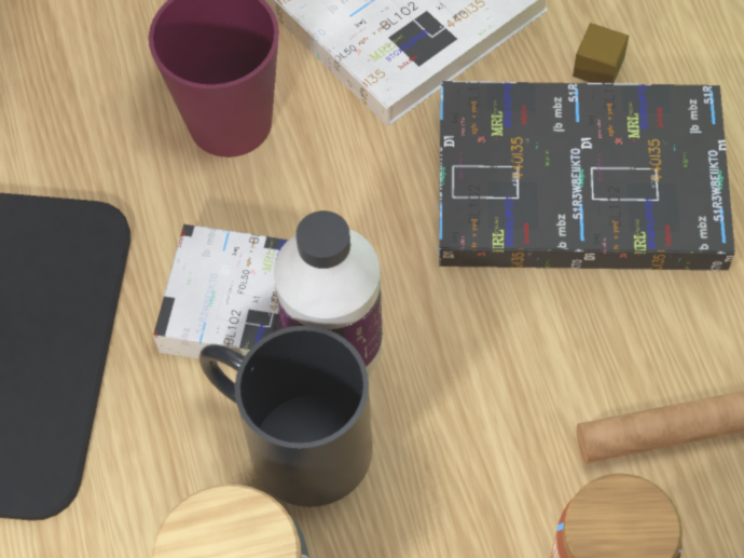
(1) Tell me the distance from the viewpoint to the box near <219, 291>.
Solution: 95.5cm
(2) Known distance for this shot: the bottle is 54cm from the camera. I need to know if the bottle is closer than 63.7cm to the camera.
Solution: yes
